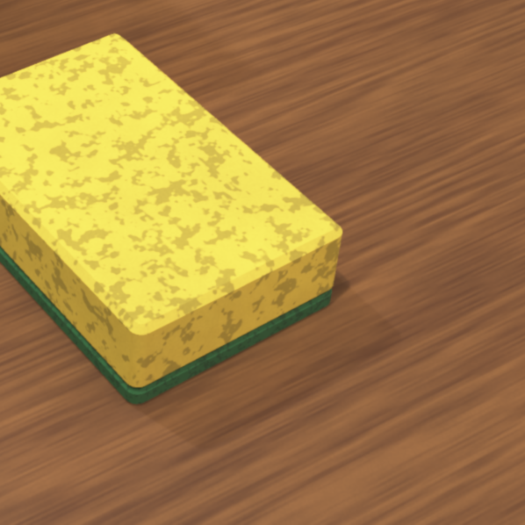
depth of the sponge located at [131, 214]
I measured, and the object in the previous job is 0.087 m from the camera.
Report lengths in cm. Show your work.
Actual size: about 7.8 cm
Endpoints: (31, 294), (219, 122)
Apparent size = sqrt((219 - 31)^2 + (294 - 122)^2) = 255 px
Focal length: about 1610 px
Distance = focal length * actual size / apparent size = 1610 * 7.8 / 255 = 49.2 cm
